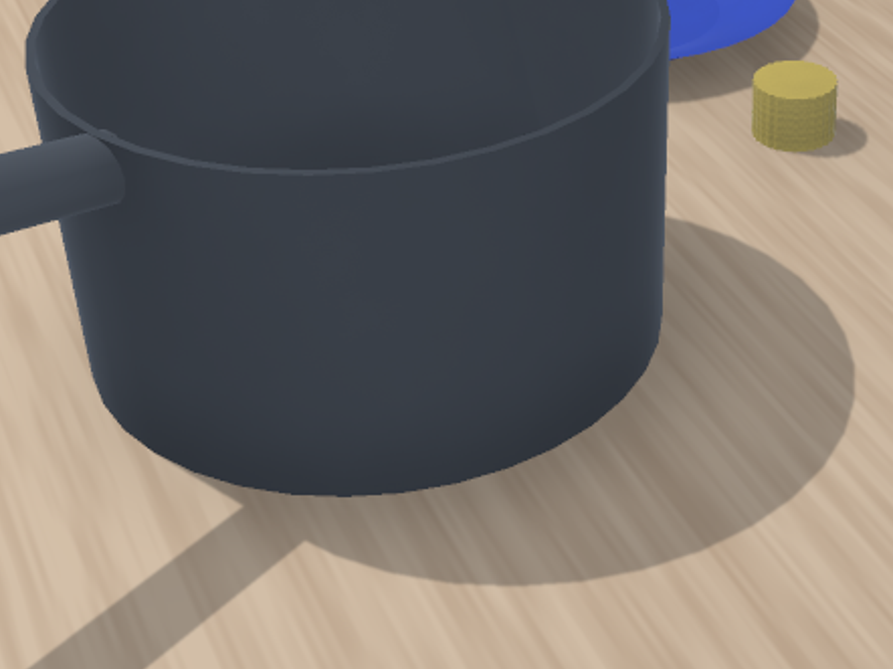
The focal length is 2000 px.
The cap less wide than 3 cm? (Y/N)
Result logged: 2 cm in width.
Y
